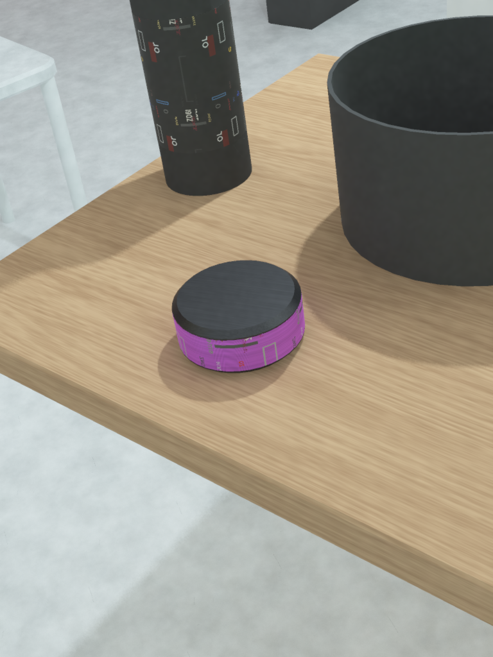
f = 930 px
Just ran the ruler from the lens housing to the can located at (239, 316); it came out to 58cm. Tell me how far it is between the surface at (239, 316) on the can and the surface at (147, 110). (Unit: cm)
About 202.7 centimeters

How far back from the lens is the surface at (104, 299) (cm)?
About 67.5 centimeters

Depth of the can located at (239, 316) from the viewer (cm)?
58 centimeters

